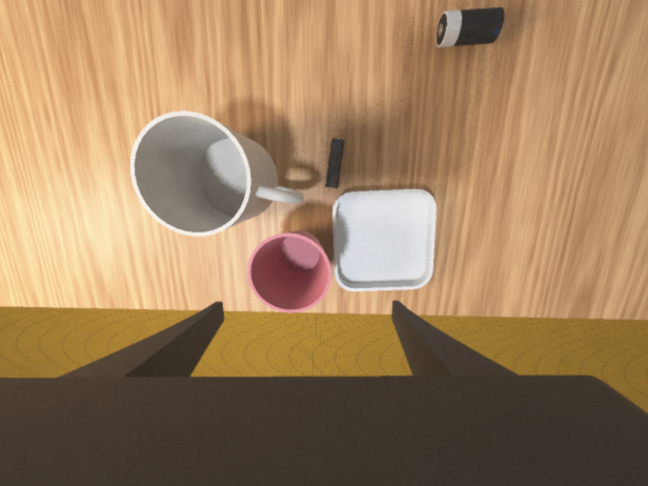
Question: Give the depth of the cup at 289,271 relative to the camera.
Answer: 303 mm

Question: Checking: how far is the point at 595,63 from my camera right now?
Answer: 252 mm

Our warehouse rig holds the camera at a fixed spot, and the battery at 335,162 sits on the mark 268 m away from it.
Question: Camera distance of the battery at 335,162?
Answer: About 268 mm, going by the photo. Is 268 m a typo?

